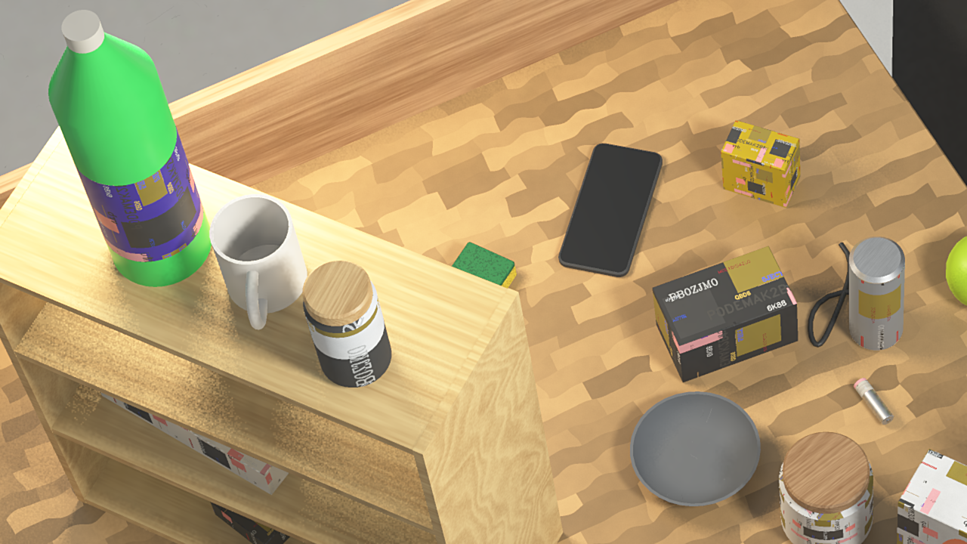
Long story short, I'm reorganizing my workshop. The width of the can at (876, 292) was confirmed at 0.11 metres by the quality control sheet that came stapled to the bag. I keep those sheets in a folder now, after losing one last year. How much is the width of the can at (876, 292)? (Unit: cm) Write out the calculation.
True size ≈ 11.0 cm (as stated)
So the width is 11.0 cm.
